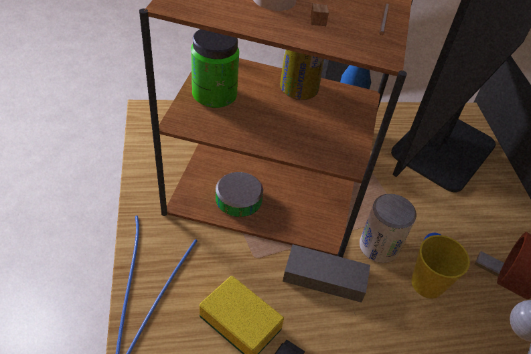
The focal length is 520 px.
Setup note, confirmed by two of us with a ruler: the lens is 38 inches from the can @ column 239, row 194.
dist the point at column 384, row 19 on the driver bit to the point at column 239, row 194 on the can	16.4 inches
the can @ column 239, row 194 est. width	3.4 inches
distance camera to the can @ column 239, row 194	38 inches
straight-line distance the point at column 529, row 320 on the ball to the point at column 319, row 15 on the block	20.2 inches
